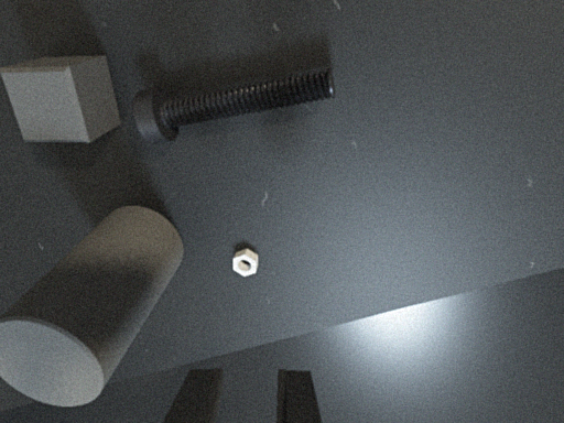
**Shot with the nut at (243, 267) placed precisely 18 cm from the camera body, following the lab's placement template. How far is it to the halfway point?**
Going by the figure you gave, it's 9 cm.

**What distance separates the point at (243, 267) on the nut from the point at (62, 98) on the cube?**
It comes to 9.3 cm.

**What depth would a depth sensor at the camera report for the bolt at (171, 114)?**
The depth is 14.1 cm.

